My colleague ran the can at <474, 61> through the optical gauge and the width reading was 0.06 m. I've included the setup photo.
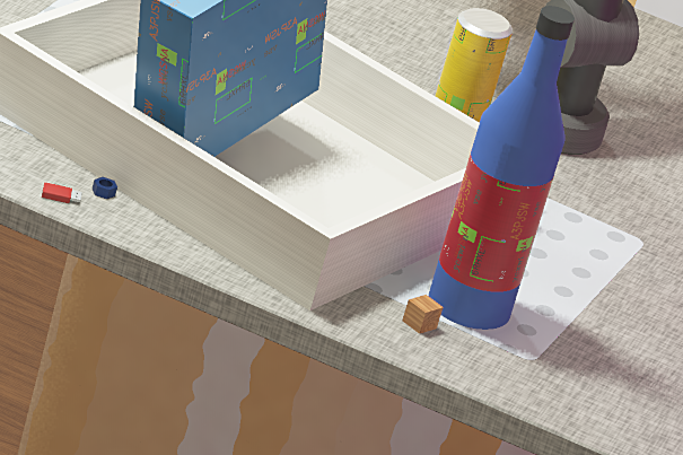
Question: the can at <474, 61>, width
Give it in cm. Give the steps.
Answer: Real span ≈ 6.0 cm (your figure)
No estimate is needed, so the answer is 6.0 cm.
